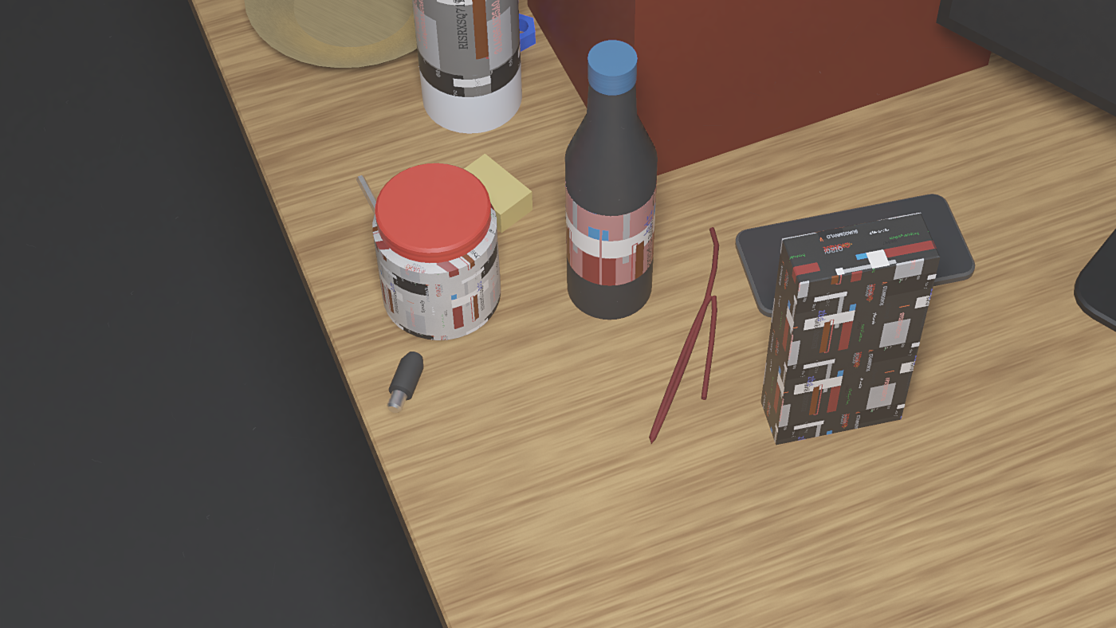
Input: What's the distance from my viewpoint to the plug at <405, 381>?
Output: about 129.4 cm
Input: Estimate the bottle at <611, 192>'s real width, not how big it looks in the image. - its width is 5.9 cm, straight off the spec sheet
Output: 5.9 cm
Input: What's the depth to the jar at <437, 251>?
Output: about 126.3 cm
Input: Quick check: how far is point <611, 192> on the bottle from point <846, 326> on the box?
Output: about 17.5 cm
